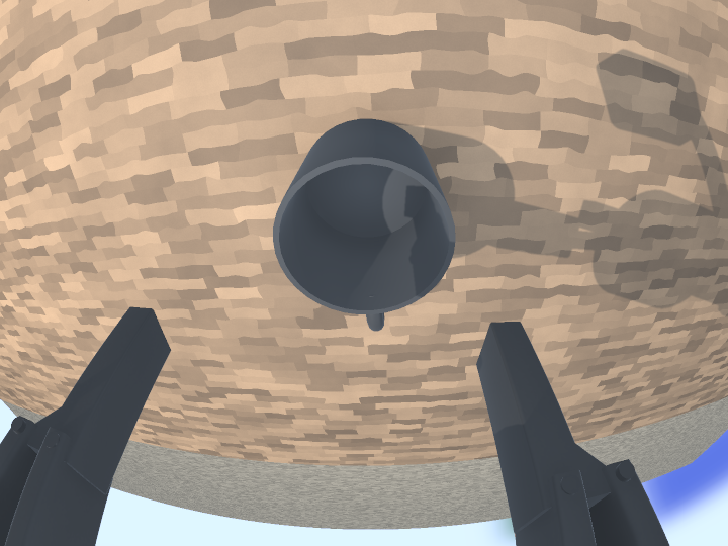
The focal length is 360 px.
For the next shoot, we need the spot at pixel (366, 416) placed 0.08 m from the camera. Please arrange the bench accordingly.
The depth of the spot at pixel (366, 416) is 0.39 m.
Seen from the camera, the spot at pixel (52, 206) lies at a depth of 0.24 m.
